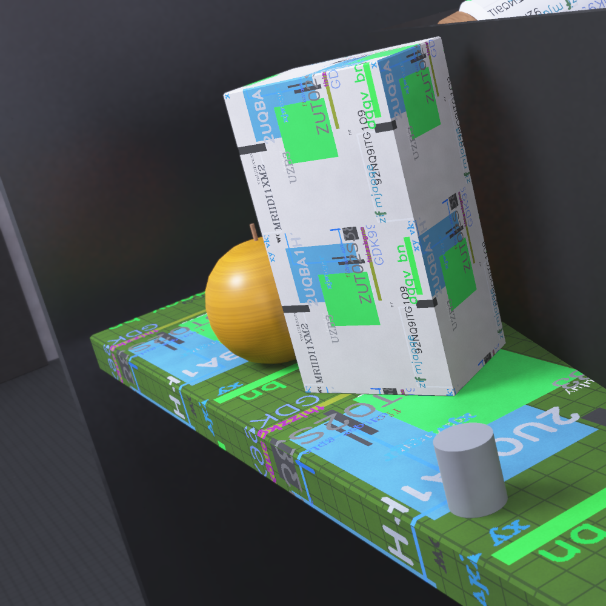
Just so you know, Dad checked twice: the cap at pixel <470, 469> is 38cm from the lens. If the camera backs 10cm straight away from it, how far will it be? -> 48cm
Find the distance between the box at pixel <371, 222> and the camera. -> around 48.6cm
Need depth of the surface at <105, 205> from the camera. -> around 86cm
